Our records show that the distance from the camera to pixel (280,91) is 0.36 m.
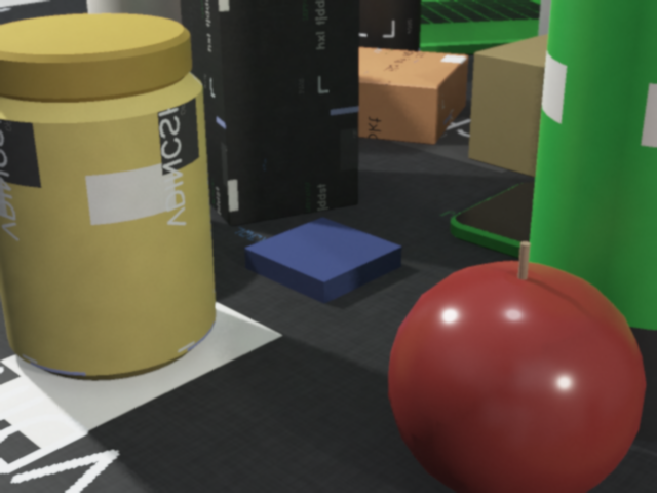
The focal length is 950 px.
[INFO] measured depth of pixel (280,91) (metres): 0.36
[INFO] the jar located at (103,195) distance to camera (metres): 0.244
